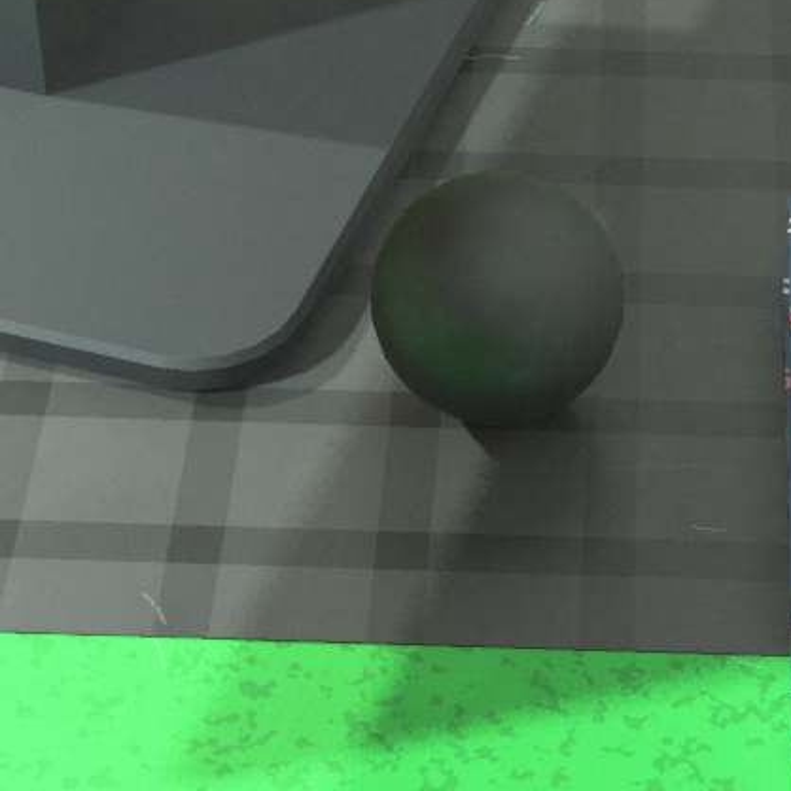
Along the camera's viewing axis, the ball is 65.3 cm out.
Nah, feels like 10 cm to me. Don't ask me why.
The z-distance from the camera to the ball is 65.3 cm.
